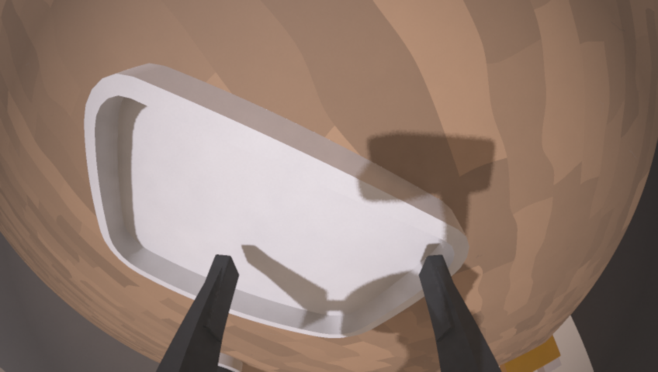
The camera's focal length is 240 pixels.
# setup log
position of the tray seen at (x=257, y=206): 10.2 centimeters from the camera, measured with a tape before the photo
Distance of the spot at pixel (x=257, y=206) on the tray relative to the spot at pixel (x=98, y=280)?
26.9 centimeters
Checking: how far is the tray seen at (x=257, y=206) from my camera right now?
10.2 centimeters
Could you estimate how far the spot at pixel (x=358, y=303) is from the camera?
15.2 centimeters
